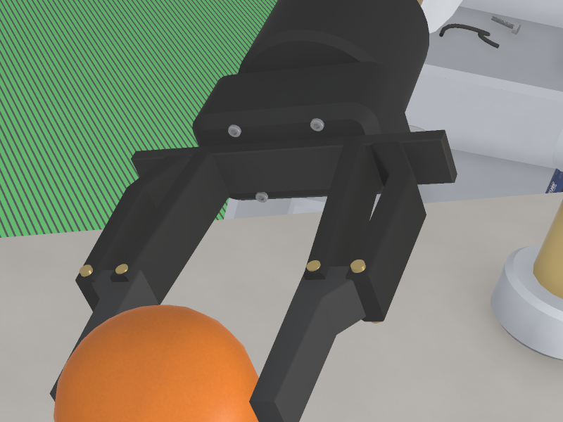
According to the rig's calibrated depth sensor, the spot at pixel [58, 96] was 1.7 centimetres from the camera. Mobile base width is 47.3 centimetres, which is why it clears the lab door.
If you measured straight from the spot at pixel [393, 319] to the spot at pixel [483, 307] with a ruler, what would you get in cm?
6.9 centimetres.
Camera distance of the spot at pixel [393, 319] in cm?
69.3 centimetres.
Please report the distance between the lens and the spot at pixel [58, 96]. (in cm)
About 258.2 centimetres, going by the photo. Is 1.7 centimetres a typo?
